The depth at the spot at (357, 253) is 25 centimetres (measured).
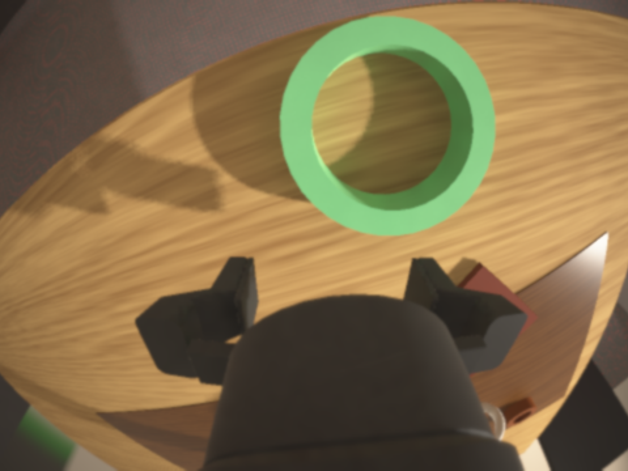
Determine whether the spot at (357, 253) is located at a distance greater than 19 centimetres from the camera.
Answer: yes
